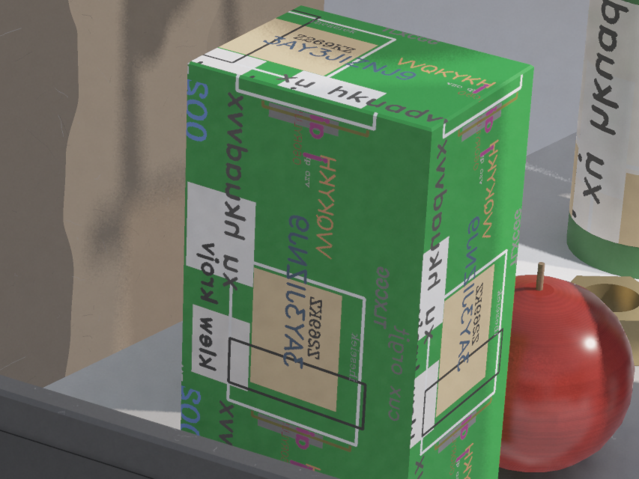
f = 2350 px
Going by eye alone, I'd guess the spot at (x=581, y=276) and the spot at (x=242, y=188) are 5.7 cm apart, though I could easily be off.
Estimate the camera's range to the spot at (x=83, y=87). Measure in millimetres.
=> 1297 mm.
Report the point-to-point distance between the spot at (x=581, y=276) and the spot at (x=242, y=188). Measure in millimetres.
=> 248 mm.
